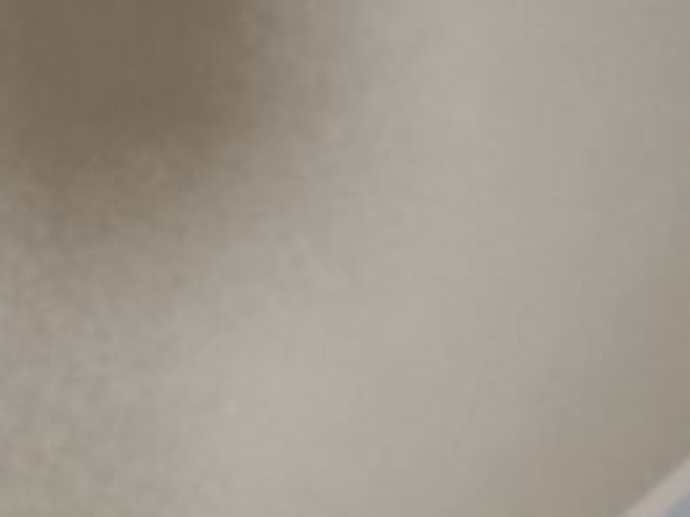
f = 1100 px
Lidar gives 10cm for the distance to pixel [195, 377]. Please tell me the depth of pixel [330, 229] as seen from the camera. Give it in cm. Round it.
The camera is 10cm from pixel [330, 229].
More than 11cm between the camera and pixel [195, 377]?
no
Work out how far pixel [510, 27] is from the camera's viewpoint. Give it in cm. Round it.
Depth: 9cm.
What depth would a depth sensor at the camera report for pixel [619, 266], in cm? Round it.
That's 9cm.
